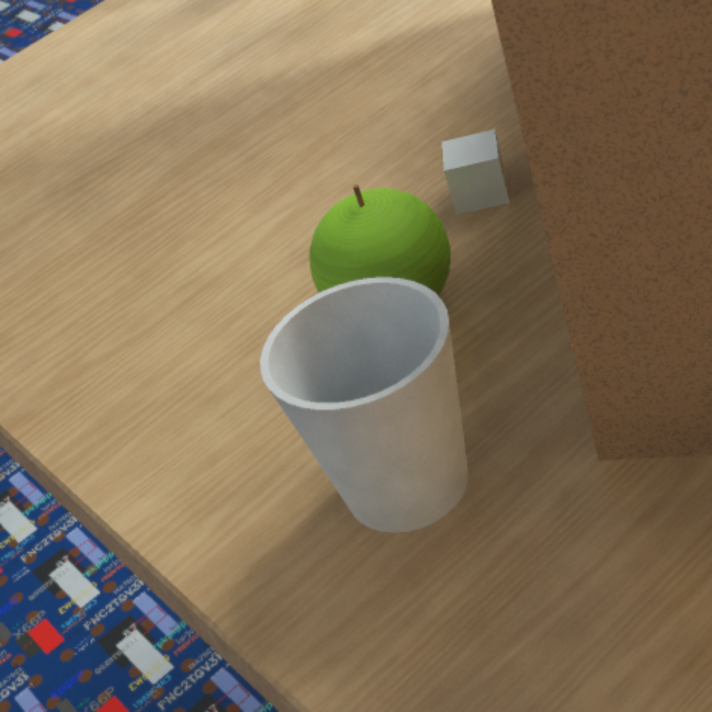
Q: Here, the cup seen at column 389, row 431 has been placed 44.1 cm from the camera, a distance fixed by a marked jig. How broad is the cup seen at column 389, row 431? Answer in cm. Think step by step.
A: Depth = 44.1 cm (your figure)
Edges: (311, 450), (452, 356)
Apparent size = sqrt((452 - 311)**2 + (450 - 356)**2) = 169 px
Focal length ~ 1270 px
Real size = depth * apparent size / focal length = 44.1 * 169 / 1270 = 5.9 cm
